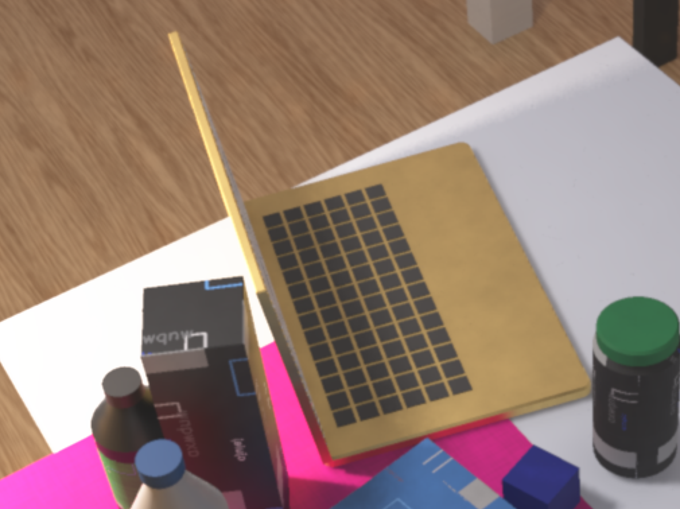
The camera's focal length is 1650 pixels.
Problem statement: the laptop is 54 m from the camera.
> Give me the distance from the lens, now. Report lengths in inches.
Roughly 54.2 inches. The 54 m figure must have the wrong number or unit.
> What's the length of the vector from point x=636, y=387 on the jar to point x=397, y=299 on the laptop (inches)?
11 inches
